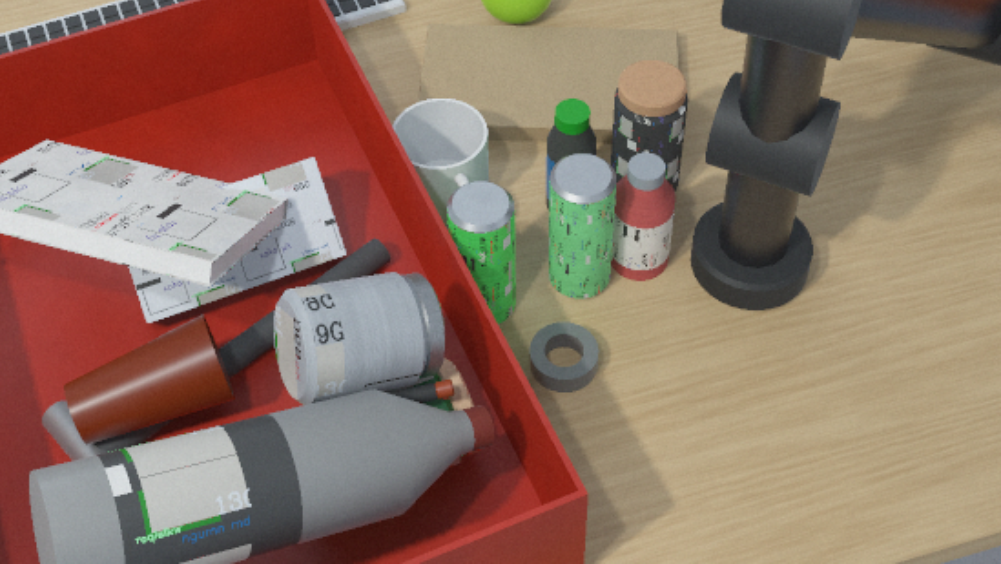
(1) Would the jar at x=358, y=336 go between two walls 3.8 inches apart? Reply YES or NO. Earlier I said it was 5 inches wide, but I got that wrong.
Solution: YES
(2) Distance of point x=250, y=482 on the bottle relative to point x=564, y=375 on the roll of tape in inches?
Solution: 12.4 inches
